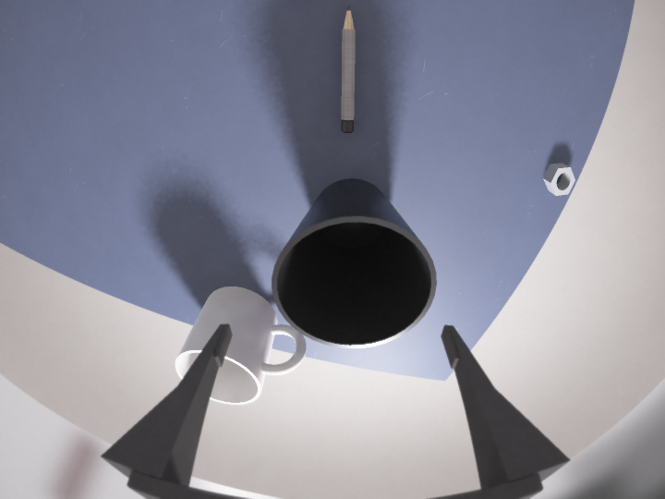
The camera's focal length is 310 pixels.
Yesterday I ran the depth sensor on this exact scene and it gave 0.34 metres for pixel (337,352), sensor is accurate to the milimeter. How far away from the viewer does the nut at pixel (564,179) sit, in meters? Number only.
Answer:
0.219
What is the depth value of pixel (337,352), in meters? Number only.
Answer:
0.34
